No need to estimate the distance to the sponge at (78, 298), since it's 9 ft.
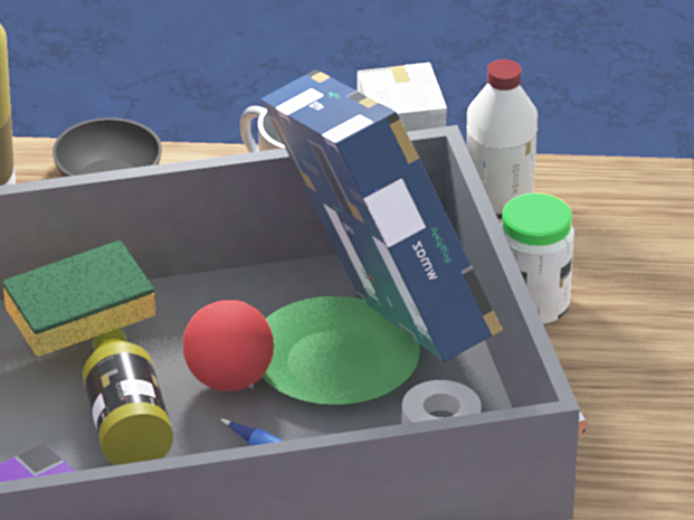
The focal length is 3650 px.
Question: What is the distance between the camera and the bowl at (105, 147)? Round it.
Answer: 10 ft.

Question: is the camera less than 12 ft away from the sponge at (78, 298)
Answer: Yes.

